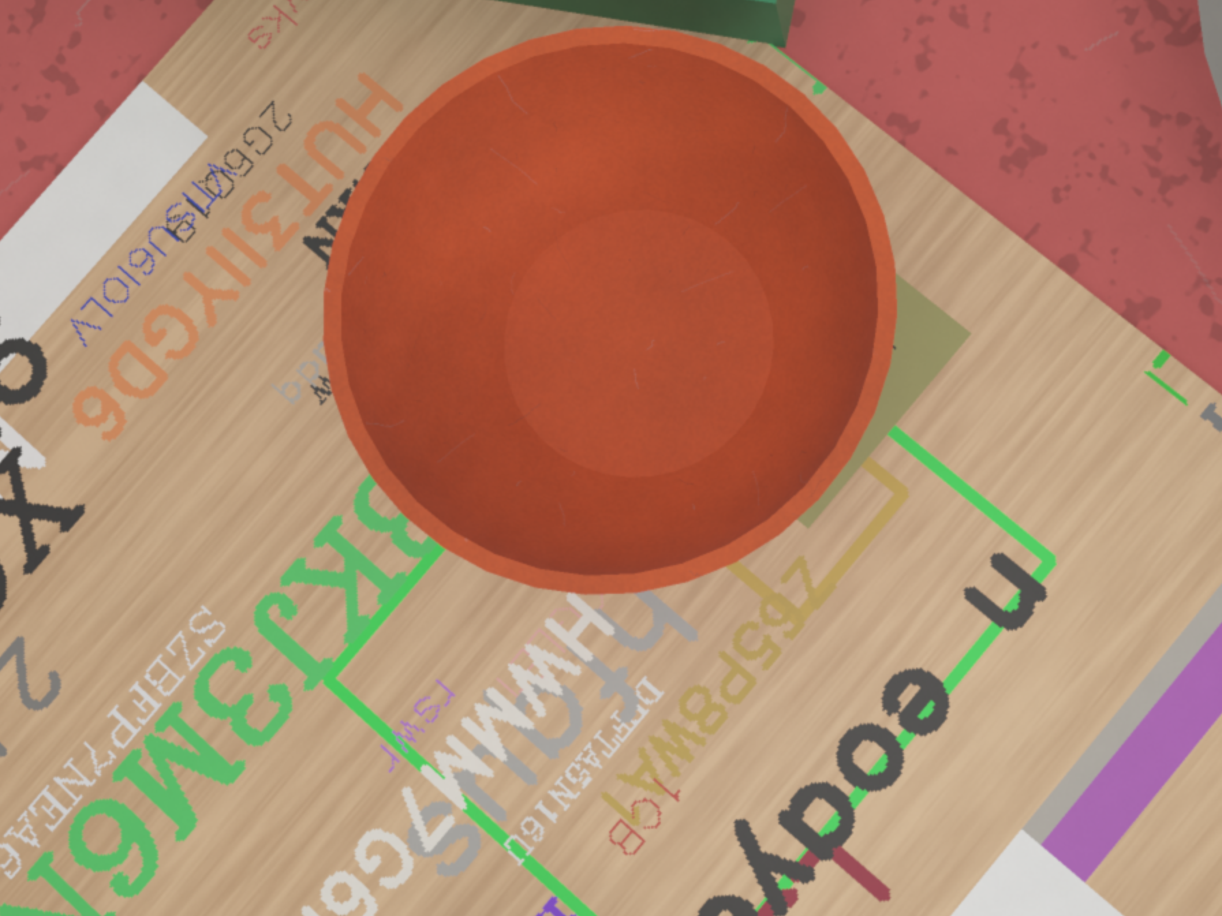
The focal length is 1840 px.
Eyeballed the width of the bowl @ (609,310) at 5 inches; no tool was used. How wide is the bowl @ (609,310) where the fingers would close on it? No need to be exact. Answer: 4 inches
